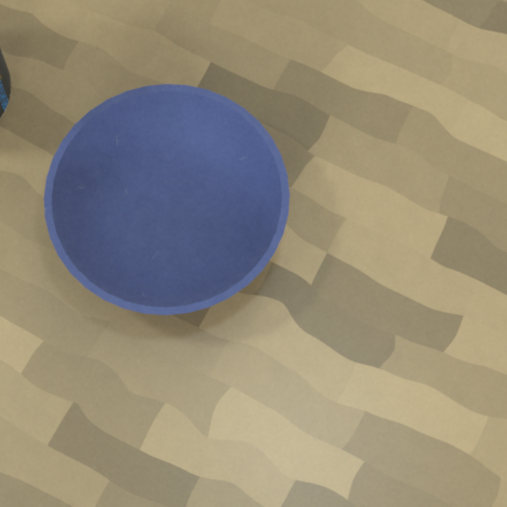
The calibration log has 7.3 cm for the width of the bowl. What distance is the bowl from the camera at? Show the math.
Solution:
True size: about 7.3 cm, as given
Opposite edges: (44, 199), (288, 199)
Apparent size = 288 - 44 = 244 px
Focal length: about 1420 px
Depth = focal length * true size / apparent size = 1420 * 7.3 / 244 = 42.5 cm
